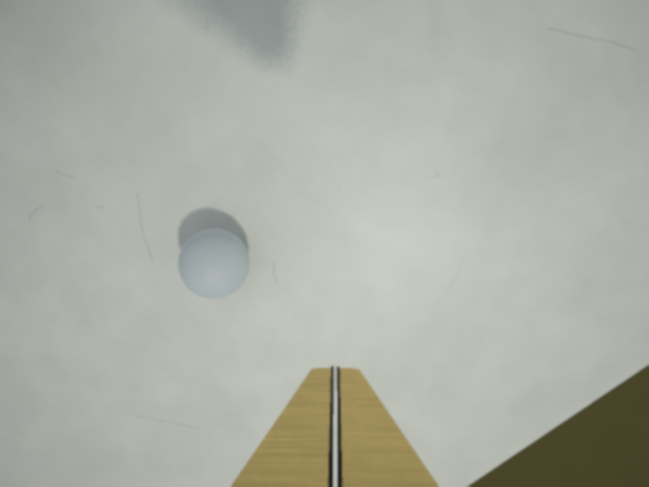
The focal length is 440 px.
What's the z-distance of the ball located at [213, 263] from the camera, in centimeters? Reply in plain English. The range from the camera to the ball located at [213, 263] is 25 cm.
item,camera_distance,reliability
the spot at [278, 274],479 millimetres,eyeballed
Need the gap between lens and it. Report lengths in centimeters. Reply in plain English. The distance from the camera to the spot at [278, 274] is 29.5 cm.
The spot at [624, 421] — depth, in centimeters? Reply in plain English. The camera is separated from the spot at [624, 421] by 108.3 cm.
